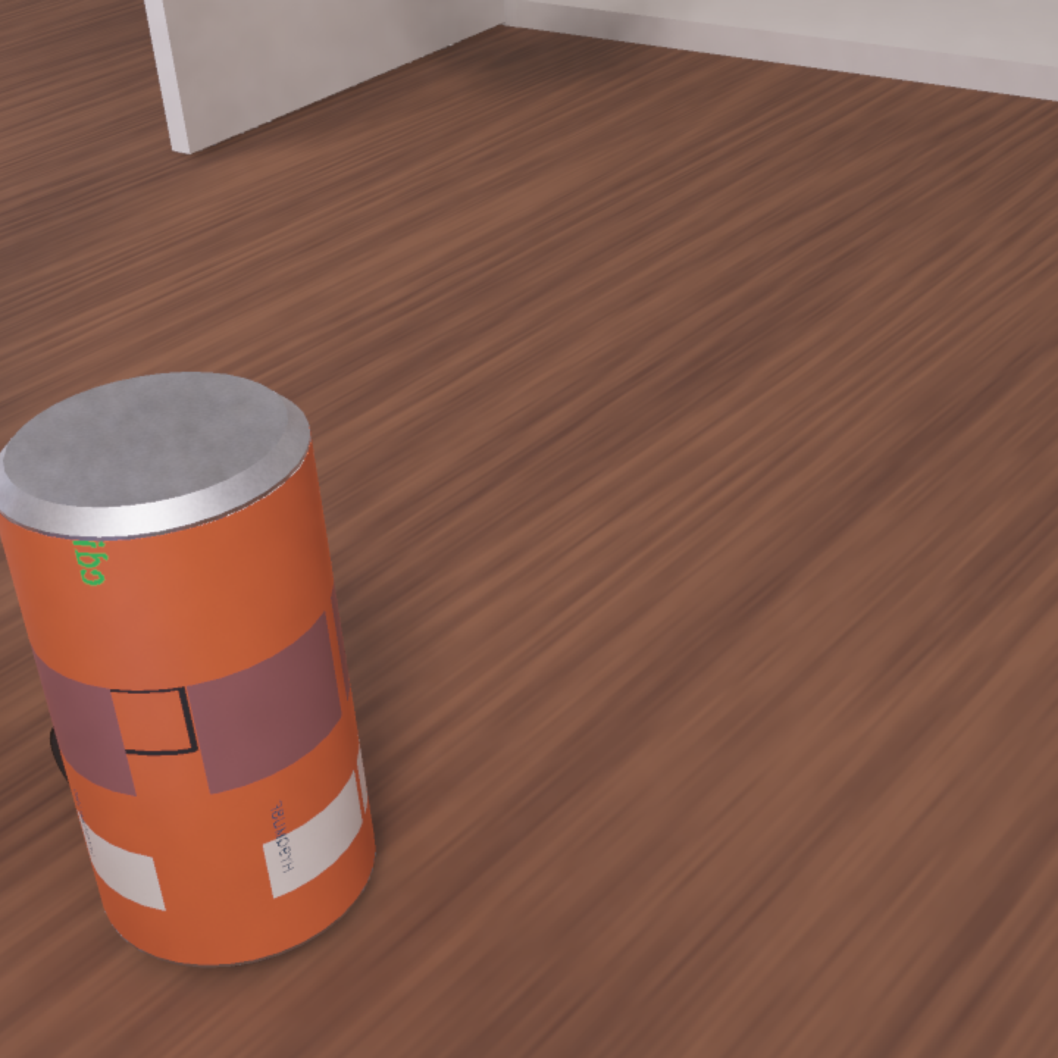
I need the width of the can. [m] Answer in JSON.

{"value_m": 0.06}

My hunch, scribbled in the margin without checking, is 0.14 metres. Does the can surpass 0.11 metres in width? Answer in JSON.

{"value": false}

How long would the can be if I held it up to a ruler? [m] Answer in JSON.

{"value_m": 0.13}

